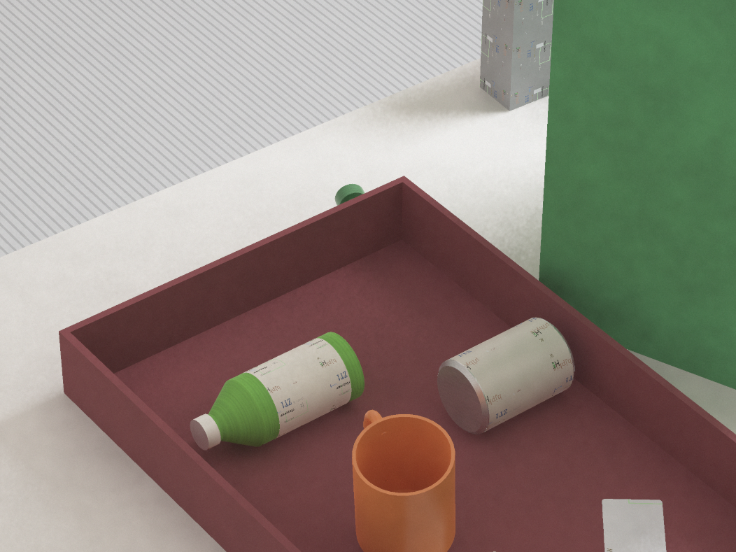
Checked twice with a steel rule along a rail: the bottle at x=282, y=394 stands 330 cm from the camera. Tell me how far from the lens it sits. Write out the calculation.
Depth ~ 330.0 cm (from the question)
So the depth is 330.0 cm.
